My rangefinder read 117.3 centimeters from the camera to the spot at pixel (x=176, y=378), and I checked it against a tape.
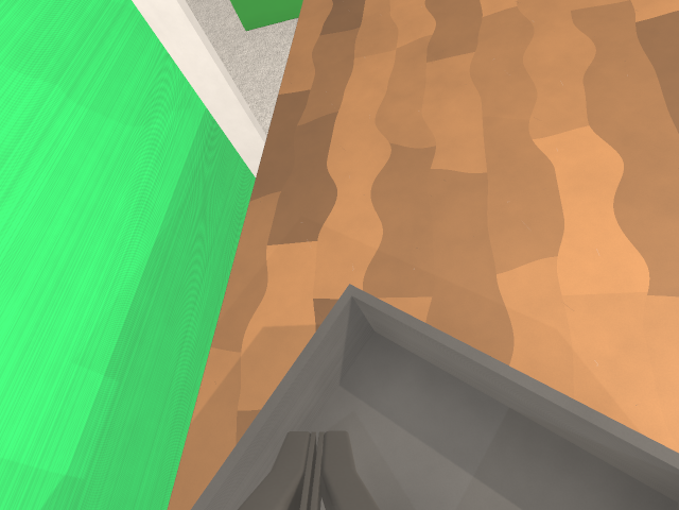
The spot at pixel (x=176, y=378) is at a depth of 117.3 centimeters.
